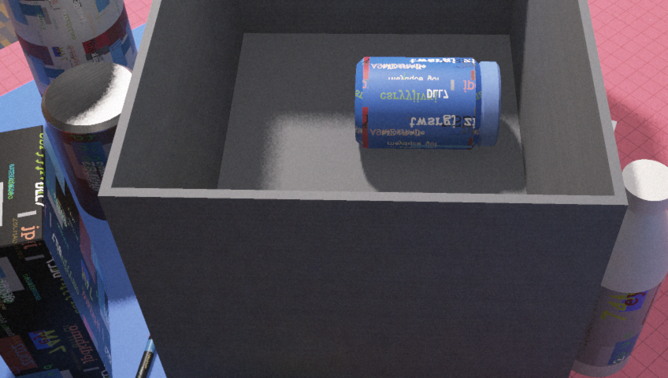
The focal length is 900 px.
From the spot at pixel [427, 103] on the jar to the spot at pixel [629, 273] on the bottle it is 9.1 inches.
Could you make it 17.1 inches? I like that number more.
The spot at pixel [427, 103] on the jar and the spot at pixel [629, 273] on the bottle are 9.1 inches apart.
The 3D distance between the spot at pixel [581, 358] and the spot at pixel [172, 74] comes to 13 inches.
